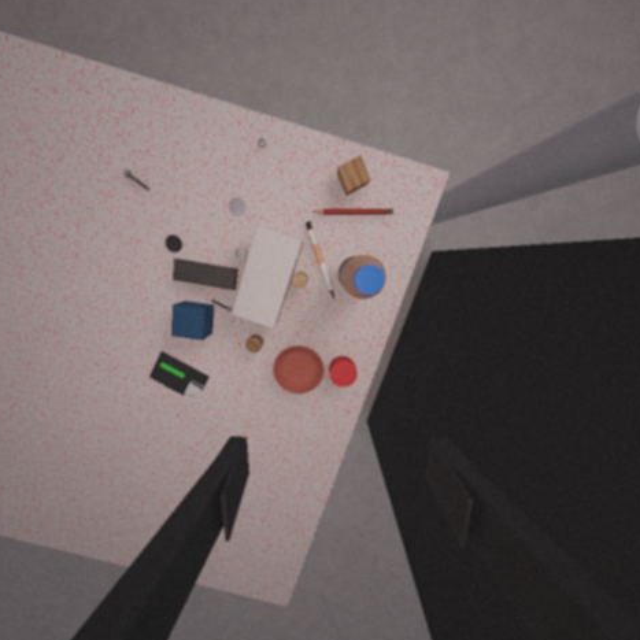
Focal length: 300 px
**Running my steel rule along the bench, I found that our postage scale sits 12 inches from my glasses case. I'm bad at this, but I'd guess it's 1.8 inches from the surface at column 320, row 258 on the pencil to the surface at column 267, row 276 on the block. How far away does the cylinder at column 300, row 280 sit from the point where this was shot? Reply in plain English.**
The z-distance from the camera to the cylinder at column 300, row 280 is 15.4 inches.

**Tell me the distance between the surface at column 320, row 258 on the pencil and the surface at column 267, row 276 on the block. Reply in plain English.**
A straight line from the surface at column 320, row 258 on the pencil to the surface at column 267, row 276 on the block would be 3.2 inches long.

